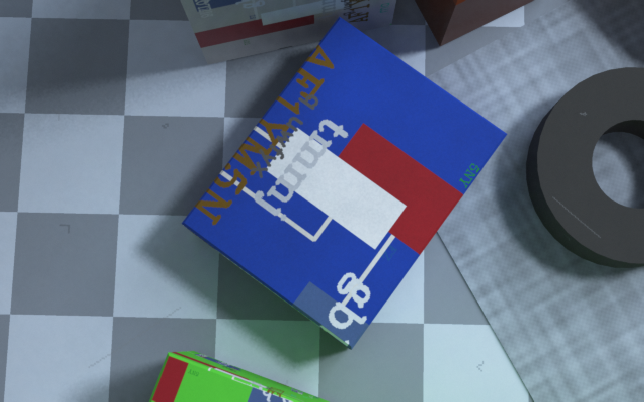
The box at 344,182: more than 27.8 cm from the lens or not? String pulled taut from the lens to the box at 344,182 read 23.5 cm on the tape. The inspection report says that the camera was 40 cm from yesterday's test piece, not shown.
nope

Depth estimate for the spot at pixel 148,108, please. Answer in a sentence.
The spot at pixel 148,108 sits 26.1 cm from the camera.

